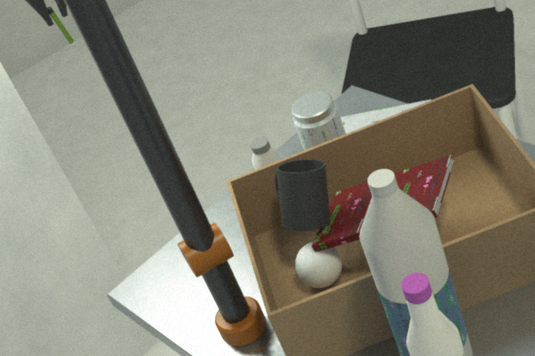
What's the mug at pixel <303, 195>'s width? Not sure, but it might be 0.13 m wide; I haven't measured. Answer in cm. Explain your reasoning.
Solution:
Depth ≈ 134.0 cm
Edge pixels: (279, 197), (327, 193)
Size in pixels = √((327 − 279)² + (197 − 193)²) = 48 px
Focal length ≈ 960 px
Physical size = depth × size in pixels / focal length = 134.0 × 48 / 960 = 6.7 cm
